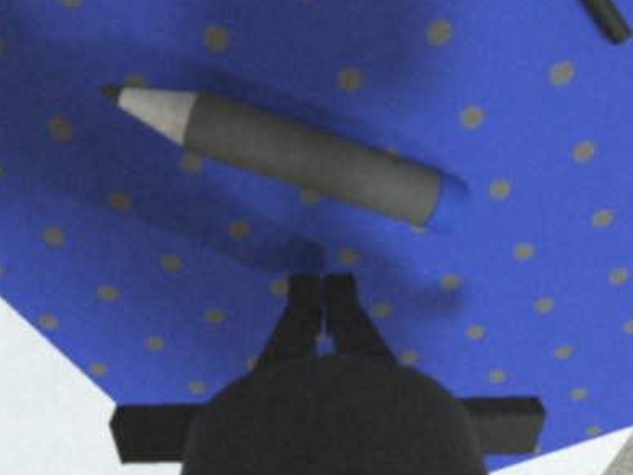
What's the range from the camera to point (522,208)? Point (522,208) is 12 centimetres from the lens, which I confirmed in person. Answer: 12 centimetres
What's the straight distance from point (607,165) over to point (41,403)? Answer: 17.6 centimetres
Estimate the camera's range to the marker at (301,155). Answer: 9.7 centimetres
